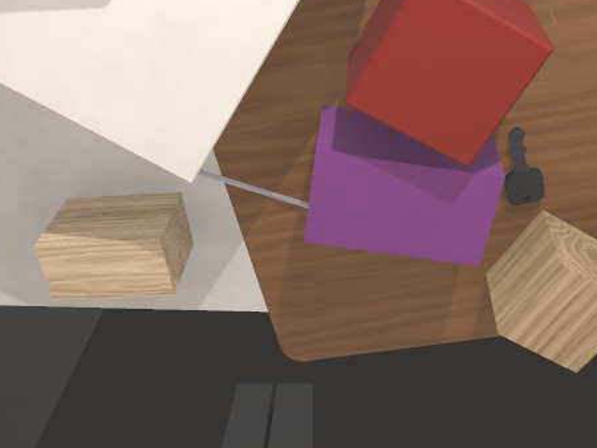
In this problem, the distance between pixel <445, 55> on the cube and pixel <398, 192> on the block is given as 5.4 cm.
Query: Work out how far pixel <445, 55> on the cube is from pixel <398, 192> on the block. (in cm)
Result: Using the given value, 5.4 cm.
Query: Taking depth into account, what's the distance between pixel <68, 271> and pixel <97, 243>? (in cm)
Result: It comes to 1.9 cm.
